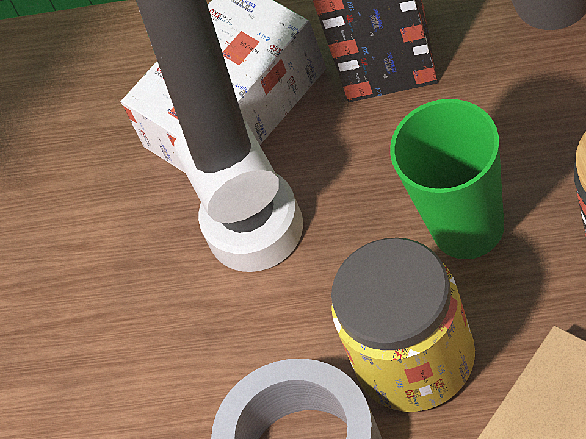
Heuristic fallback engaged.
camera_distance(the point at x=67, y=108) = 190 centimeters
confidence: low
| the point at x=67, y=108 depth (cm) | 169 |
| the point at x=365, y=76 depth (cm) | 161 |
